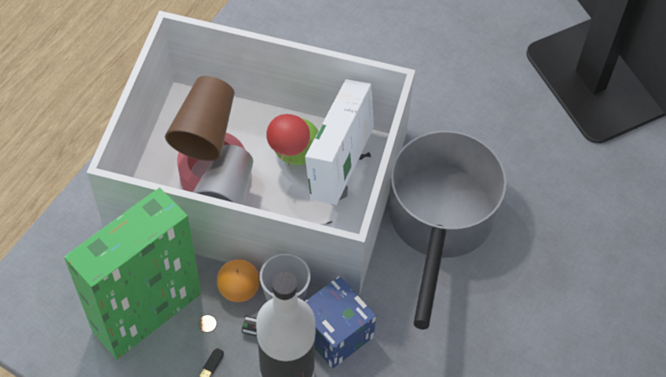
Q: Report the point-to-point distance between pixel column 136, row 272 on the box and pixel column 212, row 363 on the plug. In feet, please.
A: 0.7 feet
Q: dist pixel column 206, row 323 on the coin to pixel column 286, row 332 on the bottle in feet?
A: 0.9 feet
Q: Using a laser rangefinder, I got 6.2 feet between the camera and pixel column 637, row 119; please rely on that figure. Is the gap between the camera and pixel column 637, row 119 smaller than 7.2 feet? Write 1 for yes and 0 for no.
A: 1
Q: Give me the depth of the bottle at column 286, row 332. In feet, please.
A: 4.8 feet
